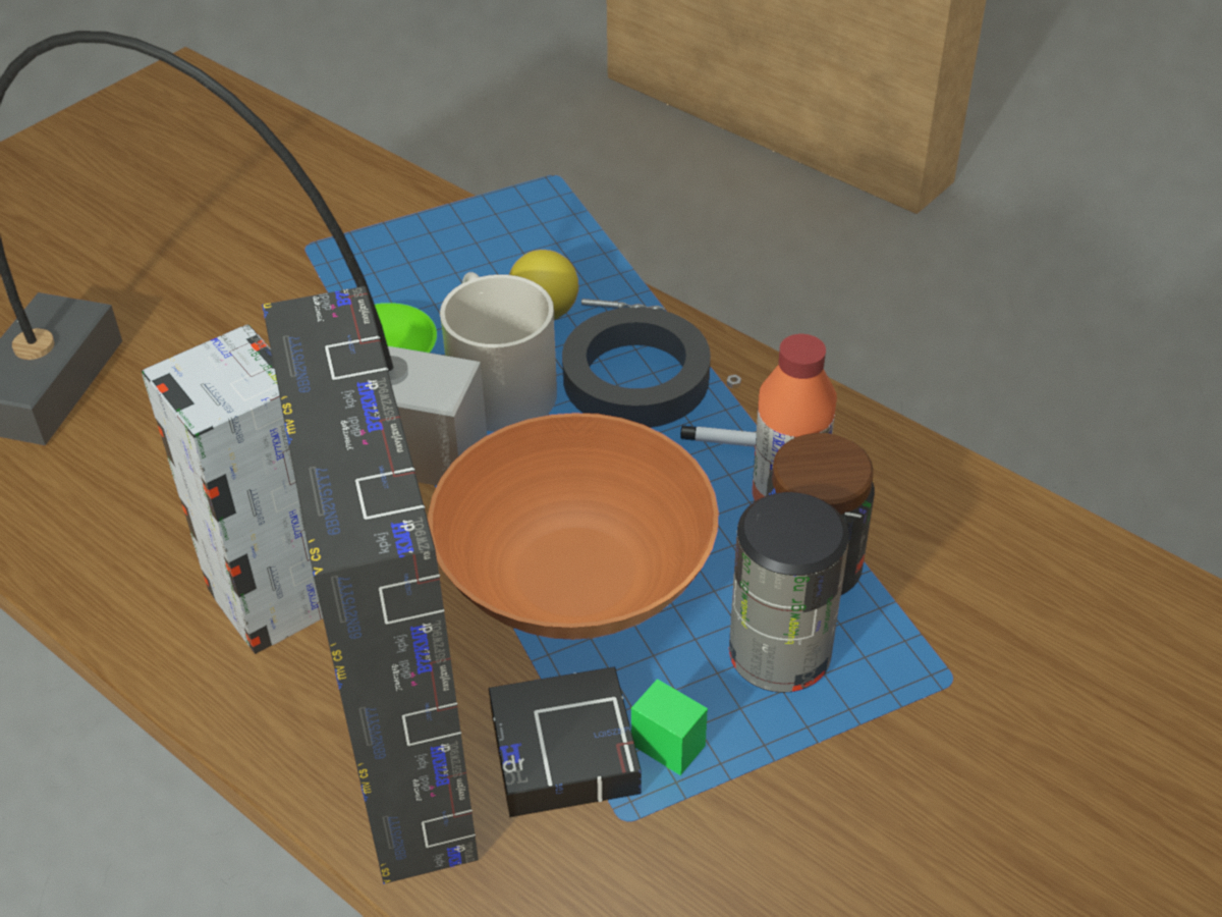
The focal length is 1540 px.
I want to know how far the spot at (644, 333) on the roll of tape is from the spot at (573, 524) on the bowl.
20 centimetres
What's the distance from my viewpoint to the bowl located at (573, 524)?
107.5 centimetres
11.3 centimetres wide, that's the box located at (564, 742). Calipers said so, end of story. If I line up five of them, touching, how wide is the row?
56.5 centimetres
